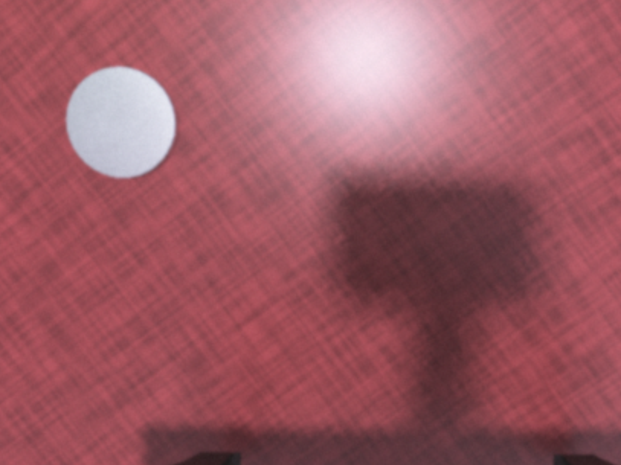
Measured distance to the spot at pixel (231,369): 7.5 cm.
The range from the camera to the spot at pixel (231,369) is 7.5 cm.
